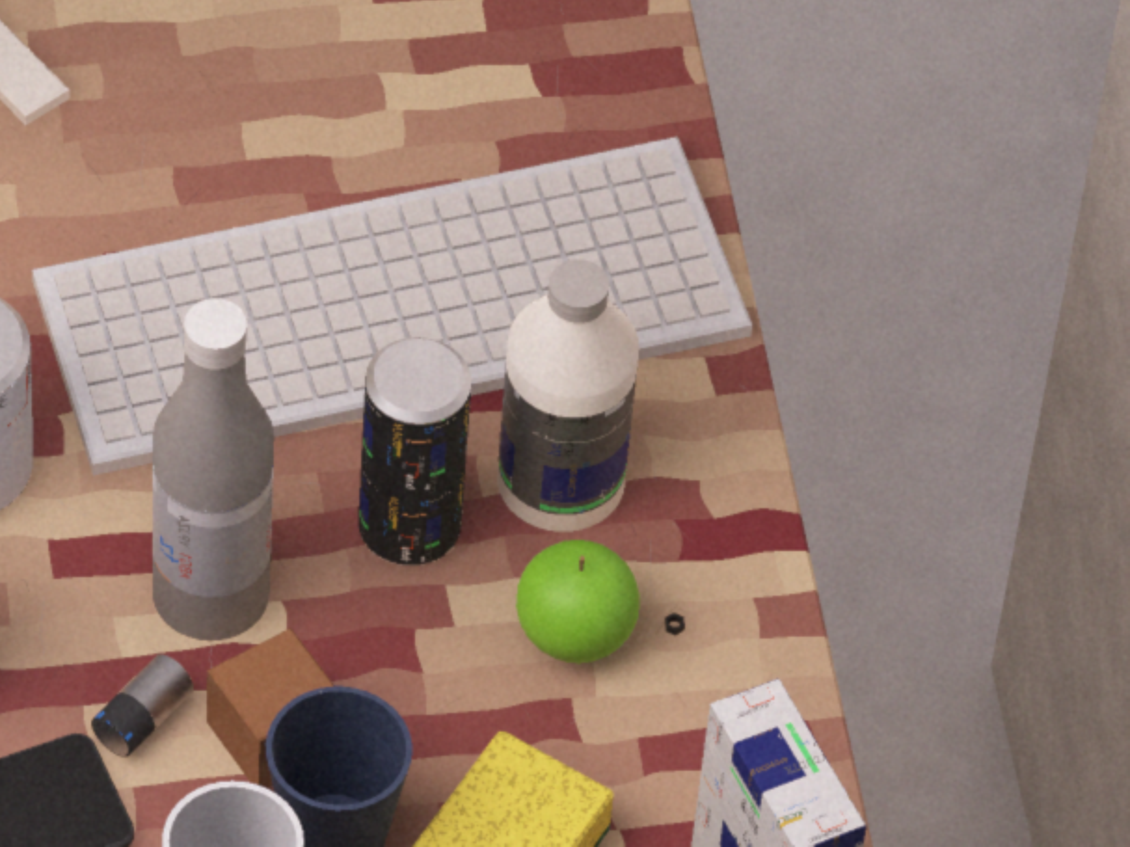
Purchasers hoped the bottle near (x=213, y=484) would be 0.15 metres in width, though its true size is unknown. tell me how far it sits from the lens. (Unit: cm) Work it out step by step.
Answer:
Real span ≈ 5.9 cm
Endpoints: (153, 469), (272, 469)
Span in pixels = 272 − 153 = 119 px
Focal length ≈ 6300 px
Depth = focal length × real span ÷ span in pixels = 6300 × 5.9 ÷ 119 = 312.4 cm
